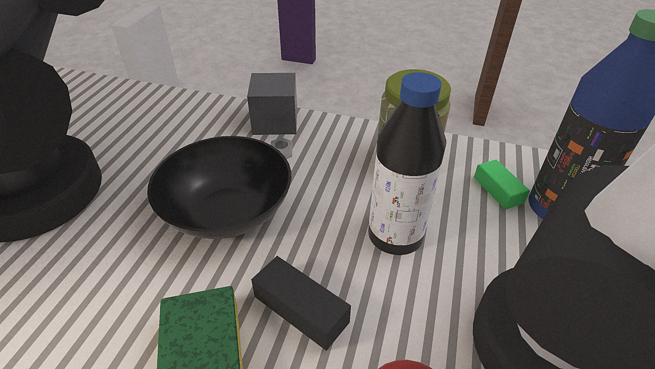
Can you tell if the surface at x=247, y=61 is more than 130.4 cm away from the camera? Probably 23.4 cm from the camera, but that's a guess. yes
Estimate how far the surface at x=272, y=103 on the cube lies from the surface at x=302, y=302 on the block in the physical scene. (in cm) 27.1 cm
